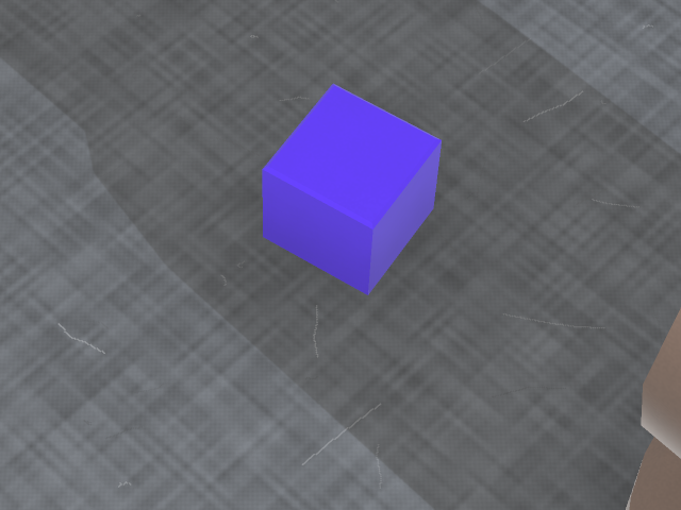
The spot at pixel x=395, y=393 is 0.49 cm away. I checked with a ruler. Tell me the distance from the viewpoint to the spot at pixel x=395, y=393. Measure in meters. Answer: That 0.49 cm doesn't fit this picture. I'd estimate 0.491 m.
